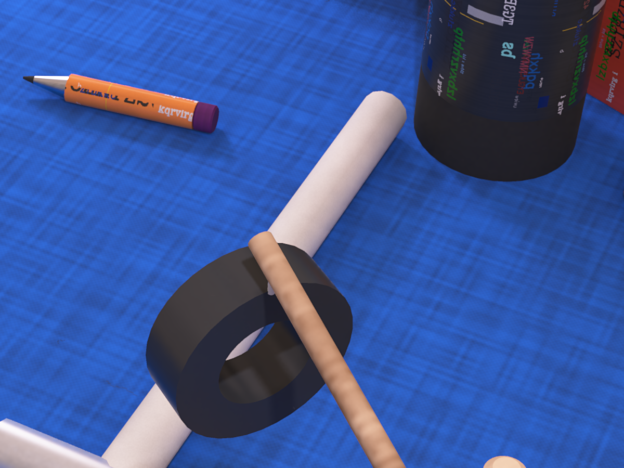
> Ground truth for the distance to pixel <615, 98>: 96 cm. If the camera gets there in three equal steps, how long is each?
32 cm.
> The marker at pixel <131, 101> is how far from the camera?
92.4 cm.
